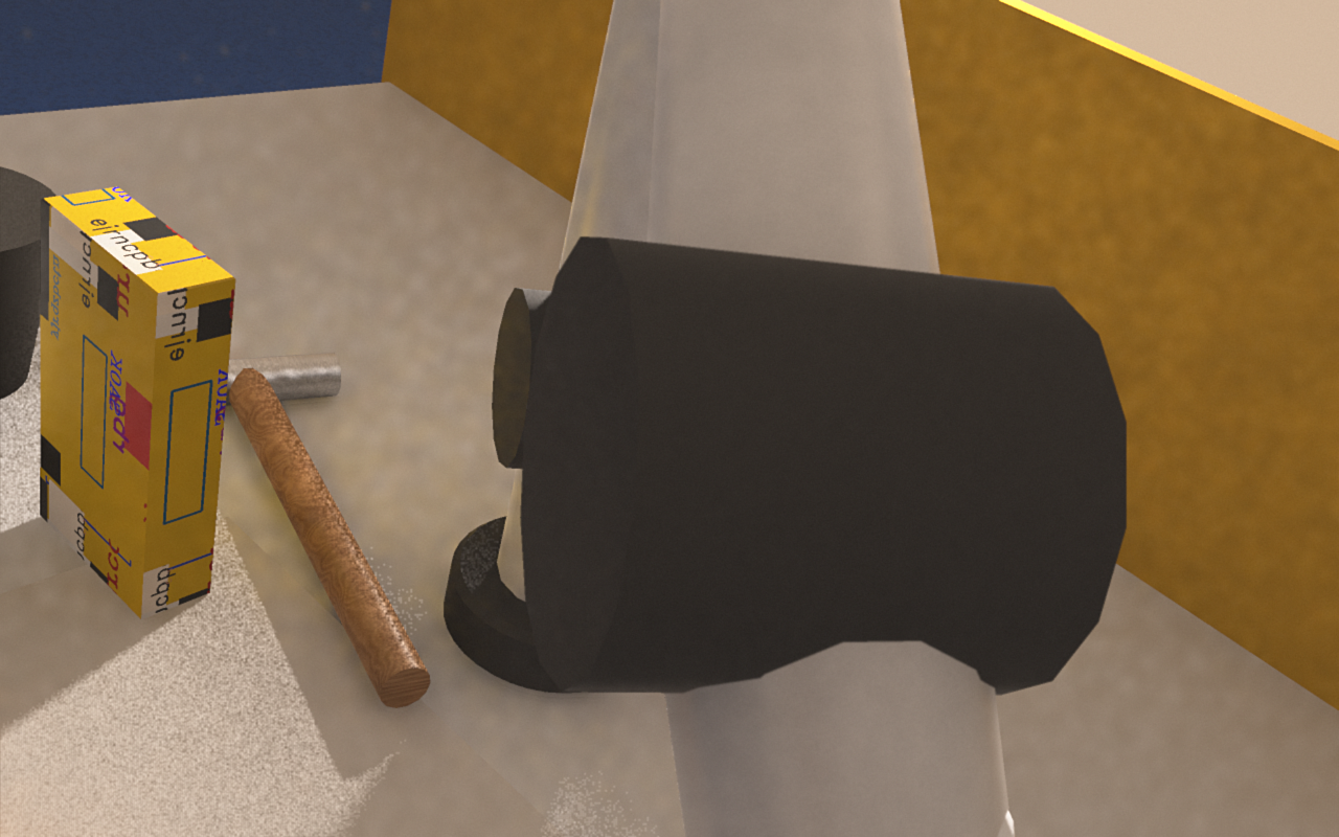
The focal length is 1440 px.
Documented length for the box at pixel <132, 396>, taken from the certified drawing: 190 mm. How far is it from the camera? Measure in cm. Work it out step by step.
Physical size ≈ 19.0 cm (given)
Edges: (136, 614), (138, 203)
Apparent size = √((138 - 136)² + (614 - 203)²) = 411 px
Distance from the camera = focal length · physical size / apparent size = 1440 · 19.0 / 411 = 66.6 cm
